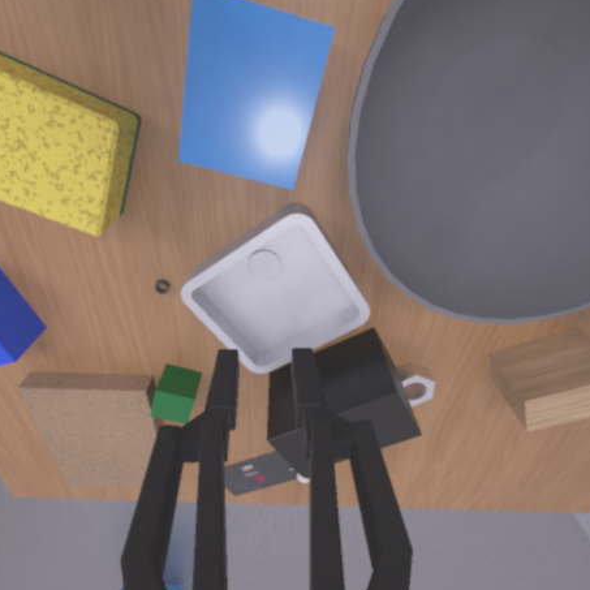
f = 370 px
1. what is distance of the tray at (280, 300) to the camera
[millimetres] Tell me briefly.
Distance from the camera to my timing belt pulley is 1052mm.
Approximately 271 mm.
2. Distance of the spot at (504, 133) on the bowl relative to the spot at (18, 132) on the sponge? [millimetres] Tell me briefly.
Approximately 256 mm.
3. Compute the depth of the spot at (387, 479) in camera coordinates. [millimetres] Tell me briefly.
Somewhere near 111 mm.
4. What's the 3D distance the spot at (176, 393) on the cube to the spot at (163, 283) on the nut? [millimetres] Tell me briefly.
~89 mm
